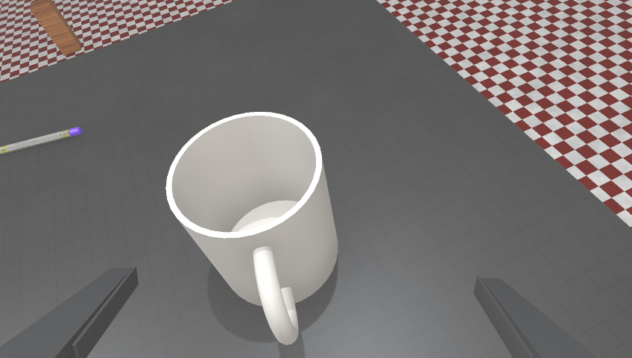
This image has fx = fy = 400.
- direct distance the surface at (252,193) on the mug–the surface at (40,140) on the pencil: 23.2 cm.
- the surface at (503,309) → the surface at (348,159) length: 21.7 cm.
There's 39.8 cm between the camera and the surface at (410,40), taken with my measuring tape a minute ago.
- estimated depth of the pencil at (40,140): 37.2 cm.
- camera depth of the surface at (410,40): 39.8 cm.
